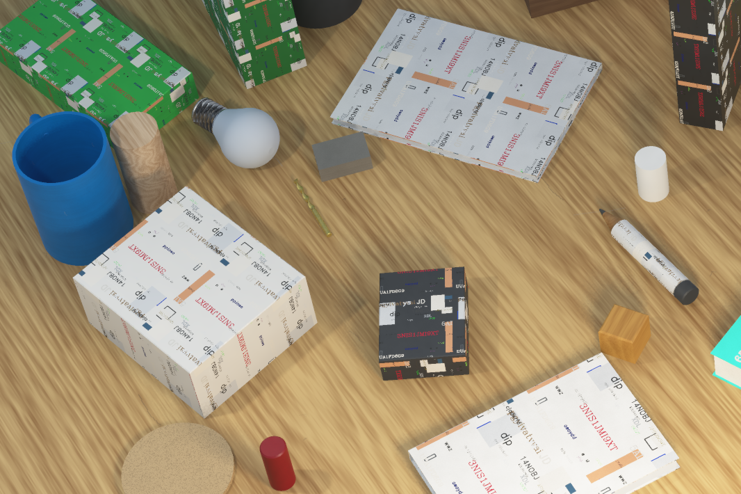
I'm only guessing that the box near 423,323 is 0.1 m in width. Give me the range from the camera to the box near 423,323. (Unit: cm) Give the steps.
True span ≈ 7.2 cm
Edge pixels: (379, 324), (468, 322)
Span in pixels = sqrt((468 - 379)^2 + (324 - 322)^2) = 89 px
Focal length ≈ 2850 px
Depth = focal length * true span / span in pixels = 2850 * 7.2 / 89 = 230.6 cm
